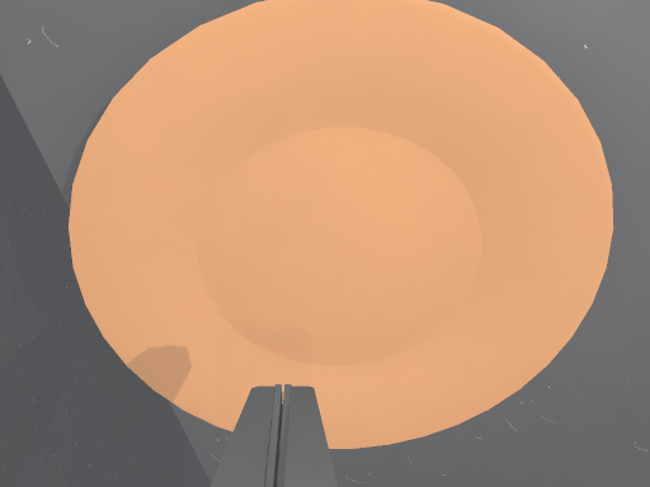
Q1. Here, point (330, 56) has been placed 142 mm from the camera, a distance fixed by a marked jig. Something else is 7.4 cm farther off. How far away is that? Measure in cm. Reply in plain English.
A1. That comes to 21.6 cm.

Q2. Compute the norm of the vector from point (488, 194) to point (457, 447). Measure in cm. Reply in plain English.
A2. I get 15.9 cm.

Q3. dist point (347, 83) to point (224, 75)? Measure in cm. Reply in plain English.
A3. It comes to 3.9 cm.

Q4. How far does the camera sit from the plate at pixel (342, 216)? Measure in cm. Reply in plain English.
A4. Depth: 18 cm.

